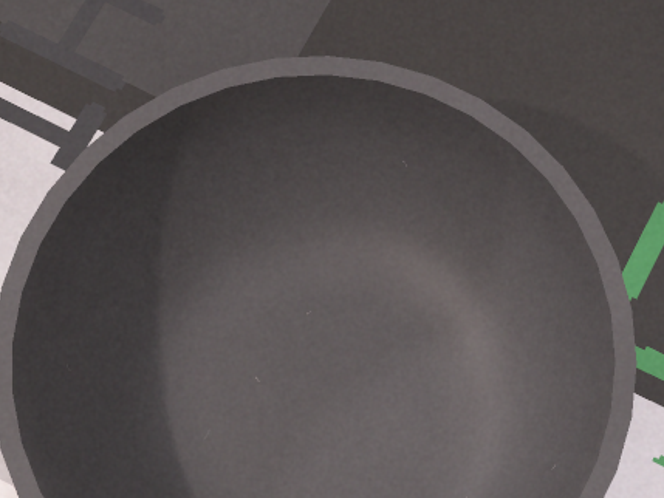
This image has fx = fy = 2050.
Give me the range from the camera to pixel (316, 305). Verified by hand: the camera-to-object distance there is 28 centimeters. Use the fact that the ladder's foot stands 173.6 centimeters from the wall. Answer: 28 centimeters.
